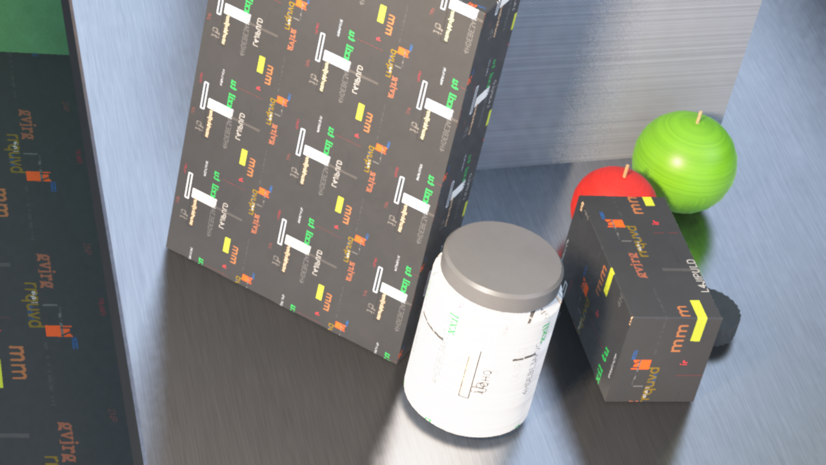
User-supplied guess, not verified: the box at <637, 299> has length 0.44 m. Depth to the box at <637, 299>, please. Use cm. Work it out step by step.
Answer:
Actual size ≈ 15.5 cm
Edges: (597, 196), (680, 401)
Size in the image = √((680 − 597)² + (401 − 196)²) = 221 px
Focal length ≈ 2440 px
Depth = focal length × actual size / size in the image = 2440 × 15.5 / 221 = 171.1 cm
